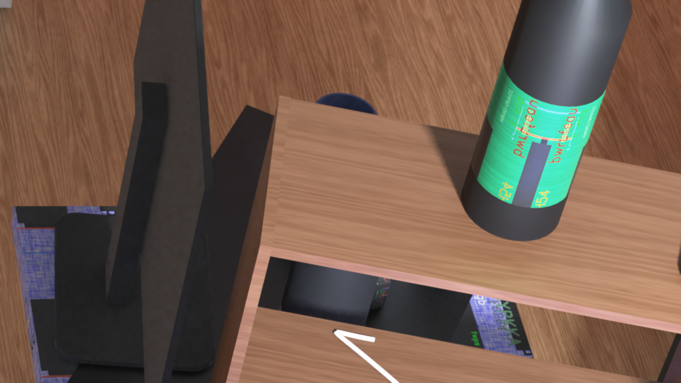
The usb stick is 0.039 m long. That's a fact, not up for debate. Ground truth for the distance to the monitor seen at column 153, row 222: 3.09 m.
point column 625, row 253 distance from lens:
2.59 m
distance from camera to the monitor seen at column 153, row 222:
3.09 m
